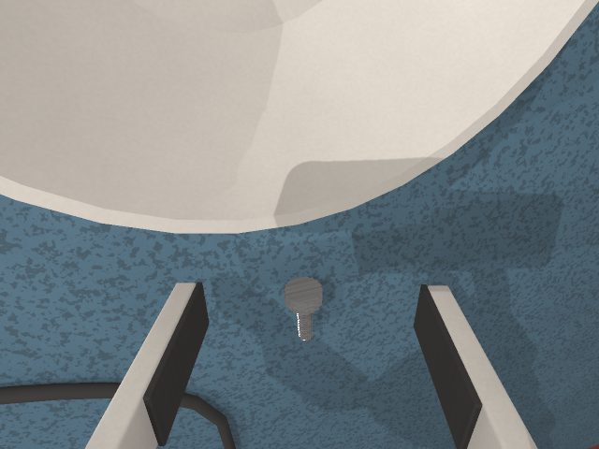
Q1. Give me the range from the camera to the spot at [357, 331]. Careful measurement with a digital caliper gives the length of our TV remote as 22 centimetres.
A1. 17 centimetres

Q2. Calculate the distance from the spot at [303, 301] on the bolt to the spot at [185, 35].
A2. 9 centimetres

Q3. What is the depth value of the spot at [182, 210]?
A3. 7 centimetres

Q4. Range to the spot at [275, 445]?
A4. 21 centimetres

